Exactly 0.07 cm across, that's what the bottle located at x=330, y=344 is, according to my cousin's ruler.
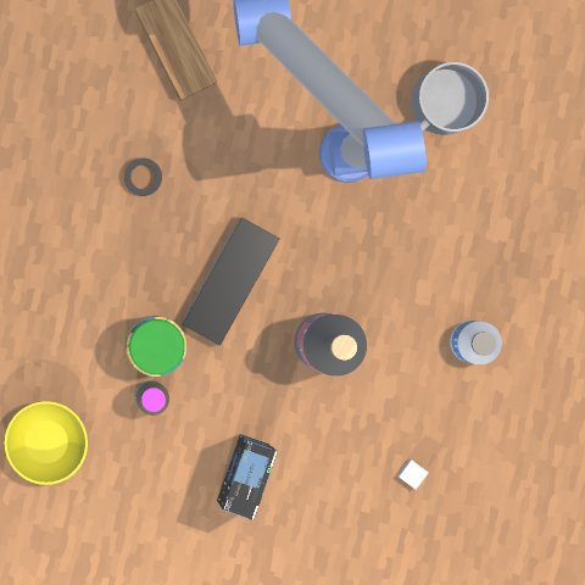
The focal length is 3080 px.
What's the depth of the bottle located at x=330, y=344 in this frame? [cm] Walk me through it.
0.07 cm can't be right, so I'll go by the picture.
Real size ≈ 7.5 cm
Edge pixels: (321, 372), (340, 314)
Size in pixels = √((340 - 321)² + (372 - 314)²) = 61 px
Distance from the camera = focal length · real size / size in pixels = 3080 · 7.5 / 61 = 378.7 cm
